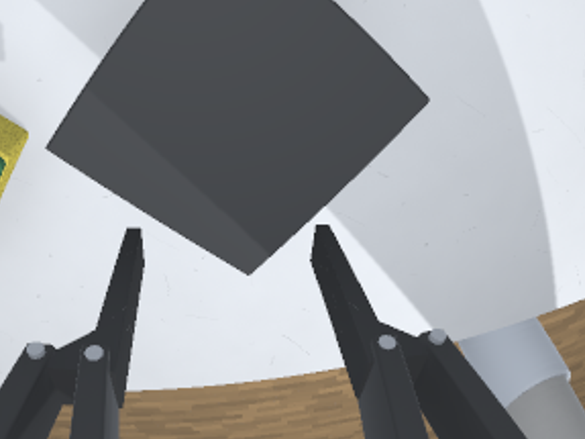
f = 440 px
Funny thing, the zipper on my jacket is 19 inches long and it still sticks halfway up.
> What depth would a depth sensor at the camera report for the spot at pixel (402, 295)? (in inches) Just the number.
10.5
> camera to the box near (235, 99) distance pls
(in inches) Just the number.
3.8
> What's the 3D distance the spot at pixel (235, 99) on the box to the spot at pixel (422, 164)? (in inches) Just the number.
5.5
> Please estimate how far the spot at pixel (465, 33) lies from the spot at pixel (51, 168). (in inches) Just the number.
7.9
